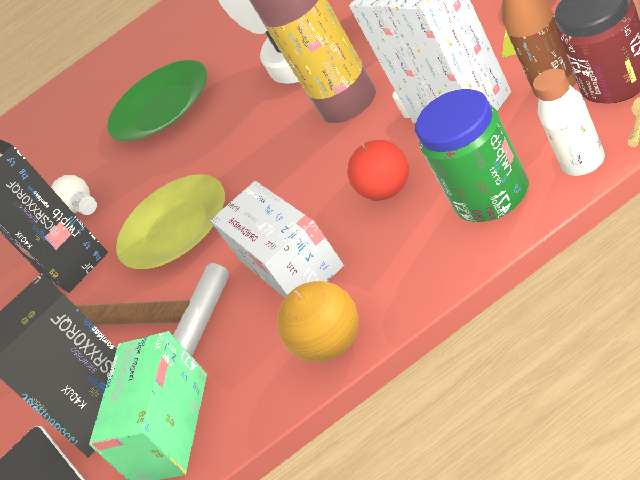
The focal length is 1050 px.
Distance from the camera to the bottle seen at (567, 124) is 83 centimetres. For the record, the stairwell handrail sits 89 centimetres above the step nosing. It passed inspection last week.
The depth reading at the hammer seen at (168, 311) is 97 centimetres.
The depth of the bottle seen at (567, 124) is 83 centimetres.
